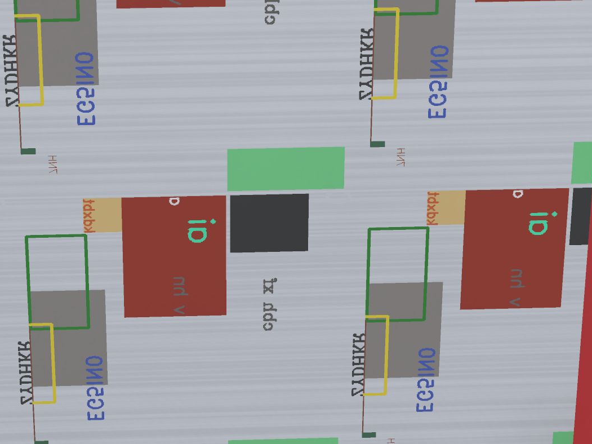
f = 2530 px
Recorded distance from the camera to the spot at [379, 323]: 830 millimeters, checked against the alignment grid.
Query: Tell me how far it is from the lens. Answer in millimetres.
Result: 830
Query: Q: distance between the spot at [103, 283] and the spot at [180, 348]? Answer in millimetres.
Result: 35
